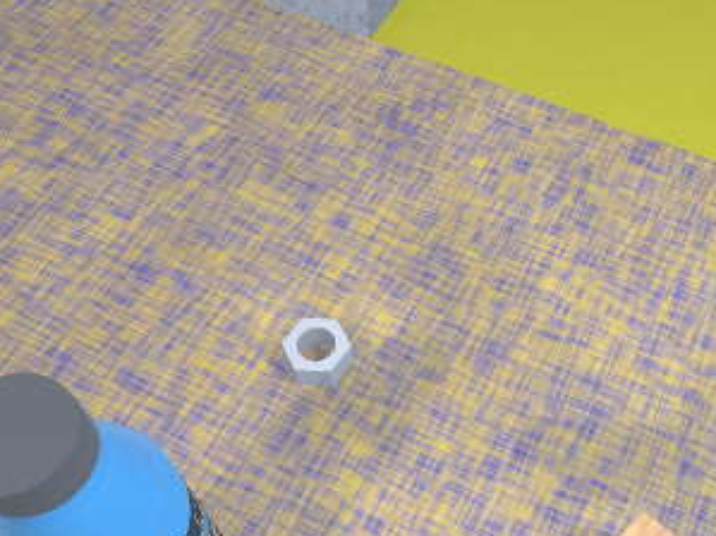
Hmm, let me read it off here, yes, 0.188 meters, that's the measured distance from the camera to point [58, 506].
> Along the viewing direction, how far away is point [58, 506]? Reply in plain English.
No need to estimate: it's 0.188 meters.
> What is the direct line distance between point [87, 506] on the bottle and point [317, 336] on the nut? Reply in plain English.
Straight line: 0.173 meters.
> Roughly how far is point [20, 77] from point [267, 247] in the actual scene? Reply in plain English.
It comes to 0.18 meters.
